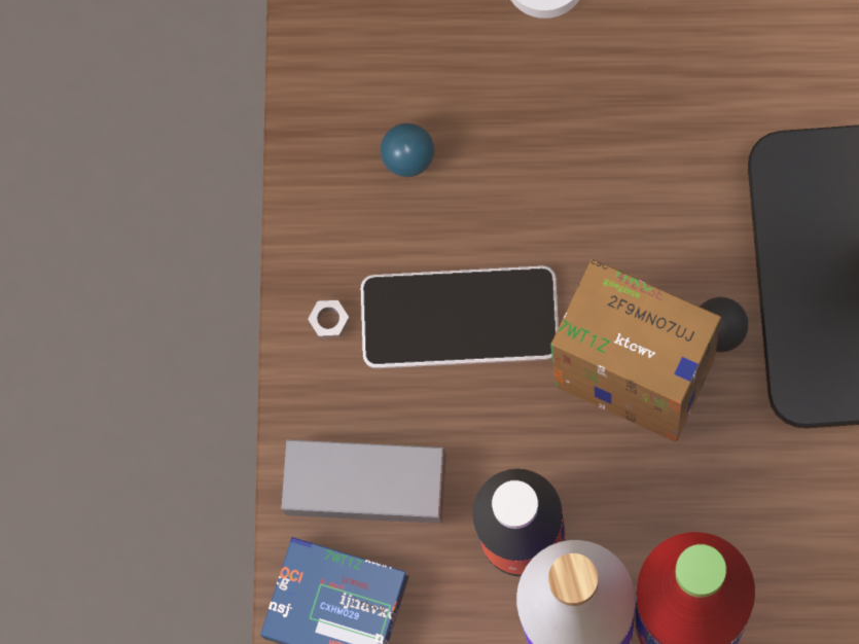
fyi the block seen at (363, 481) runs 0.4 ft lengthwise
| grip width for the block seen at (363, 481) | 0.2 ft |
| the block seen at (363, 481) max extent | 0.4 ft |
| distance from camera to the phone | 7.3 ft |
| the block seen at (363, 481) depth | 7.1 ft |
